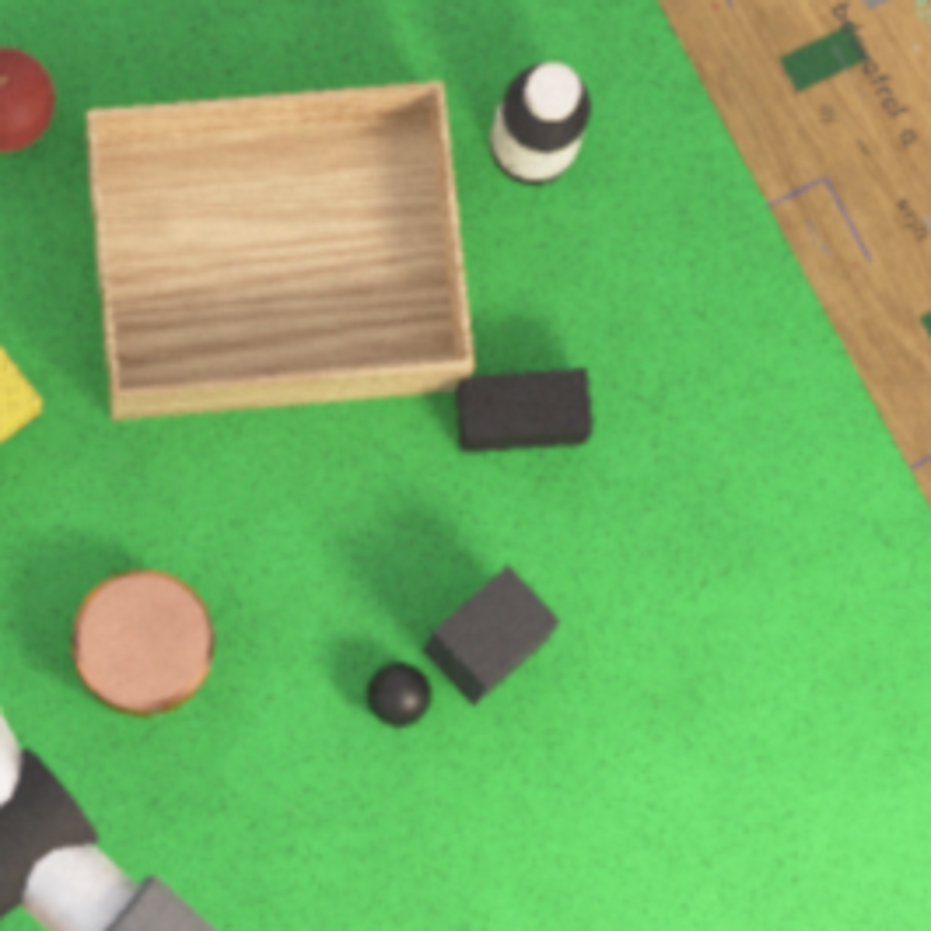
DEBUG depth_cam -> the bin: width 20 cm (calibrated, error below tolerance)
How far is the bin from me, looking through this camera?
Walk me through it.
Real size = 20.0 cm (given)
Edges: (100, 265), (456, 235)
Apparent size = sqrt((456 - 100)**2 + (265 - 235)**2) = 357 px
Focal length ~ 4110 px
Distance from the camera = focal length * real size / apparent size = 4110 * 20.0 / 357 = 230.3 cm
